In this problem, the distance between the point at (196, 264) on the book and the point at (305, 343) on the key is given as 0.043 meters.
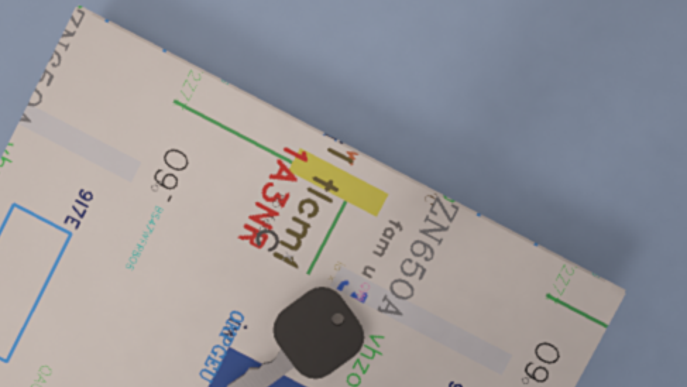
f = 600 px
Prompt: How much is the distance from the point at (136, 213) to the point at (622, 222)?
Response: I get 0.165 meters.

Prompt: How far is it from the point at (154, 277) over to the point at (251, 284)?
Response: 0.031 meters

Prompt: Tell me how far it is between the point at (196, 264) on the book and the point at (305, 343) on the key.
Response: You said it's 0.043 meters.

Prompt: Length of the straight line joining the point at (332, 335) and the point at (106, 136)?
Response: Straight line: 0.096 meters.

